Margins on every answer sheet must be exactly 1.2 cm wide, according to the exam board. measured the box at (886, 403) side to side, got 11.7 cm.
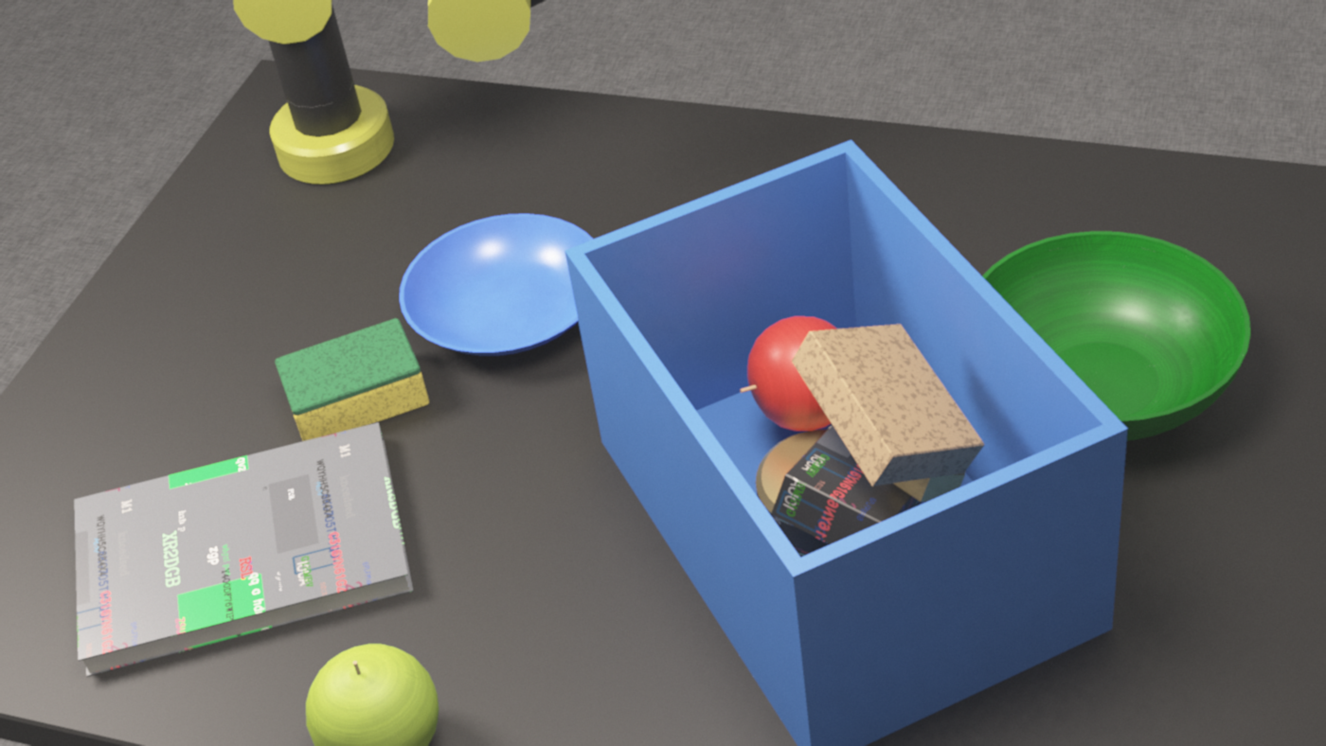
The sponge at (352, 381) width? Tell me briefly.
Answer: 10.3 cm
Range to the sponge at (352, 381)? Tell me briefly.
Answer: Depth: 148.2 cm.
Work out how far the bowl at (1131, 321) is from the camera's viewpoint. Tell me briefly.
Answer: The depth is 147.4 cm.
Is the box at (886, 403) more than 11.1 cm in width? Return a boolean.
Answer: true
